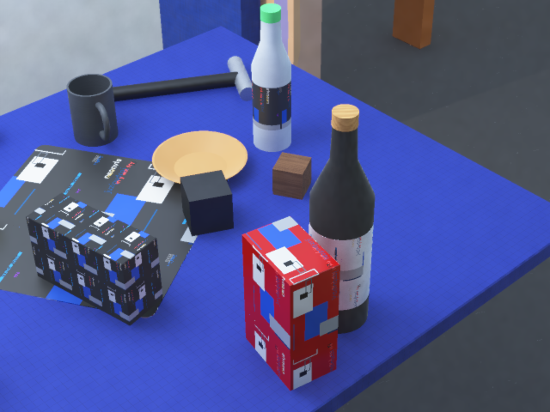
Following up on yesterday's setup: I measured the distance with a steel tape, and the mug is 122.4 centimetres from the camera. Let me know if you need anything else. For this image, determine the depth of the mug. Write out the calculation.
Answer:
Distance from the camera ≈ 122.4 cm (given)
Answer: 122.4 cm
